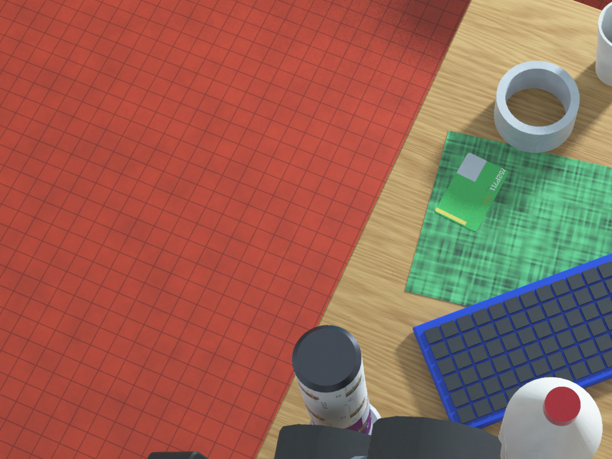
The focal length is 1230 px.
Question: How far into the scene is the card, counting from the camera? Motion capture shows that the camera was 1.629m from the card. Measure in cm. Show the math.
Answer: Distance from the camera = 162.9 cm (given)
There's nothing to calculate: the depth is 162.9 cm.
